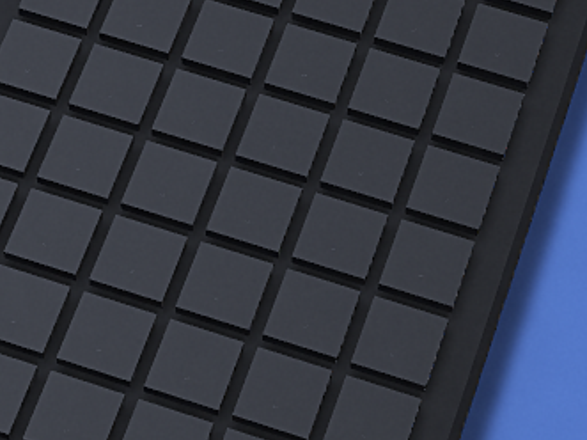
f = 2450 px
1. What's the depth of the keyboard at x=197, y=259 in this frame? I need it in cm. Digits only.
50.9
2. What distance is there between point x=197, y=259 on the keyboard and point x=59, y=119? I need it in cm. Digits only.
4.6
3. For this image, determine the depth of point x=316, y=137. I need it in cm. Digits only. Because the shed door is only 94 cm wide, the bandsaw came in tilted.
52.3
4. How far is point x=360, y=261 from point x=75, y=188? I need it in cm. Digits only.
6.2
